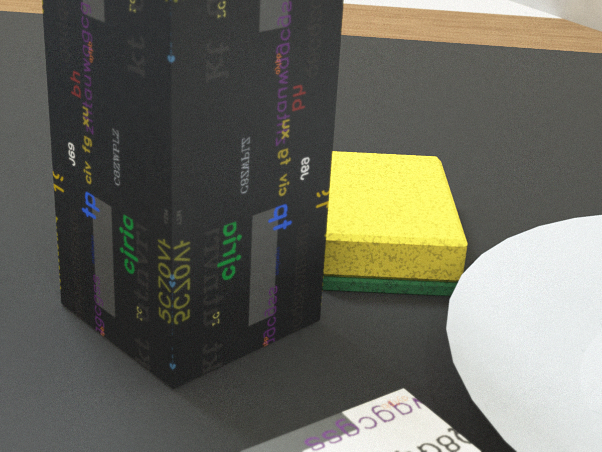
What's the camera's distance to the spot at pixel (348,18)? 441.6 centimeters.
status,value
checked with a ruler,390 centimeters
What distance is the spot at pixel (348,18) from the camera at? 390 centimeters.
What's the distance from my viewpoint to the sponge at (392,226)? 33.7 centimeters.
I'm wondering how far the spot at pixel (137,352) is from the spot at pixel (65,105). 7.5 centimeters.
